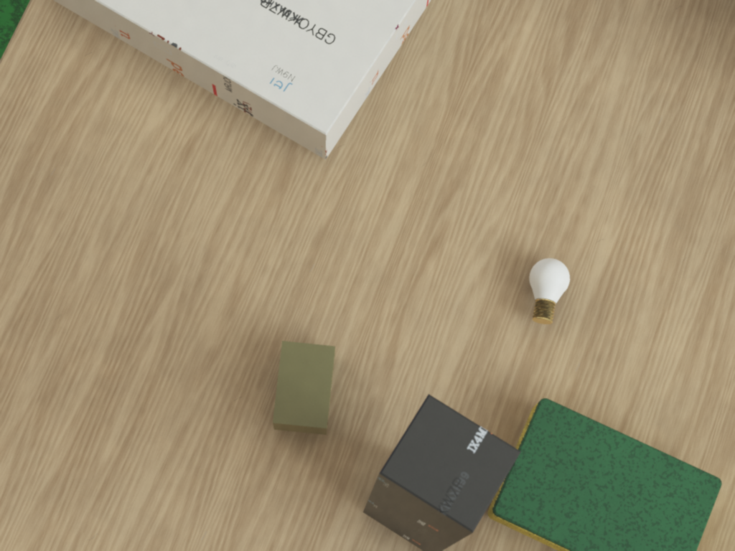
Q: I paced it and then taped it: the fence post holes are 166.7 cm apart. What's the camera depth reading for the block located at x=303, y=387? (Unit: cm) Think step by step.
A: Physical size ≈ 2.9 cm
Edge pixels: (277, 385), (330, 390)
Apparent size = √((330 - 277)² + (390 - 385)²) = 53 px
Focal length ≈ 1260 px
Distance = focal length · physical size / apparent size = 1260 · 2.9 / 53 = 68.9 cm
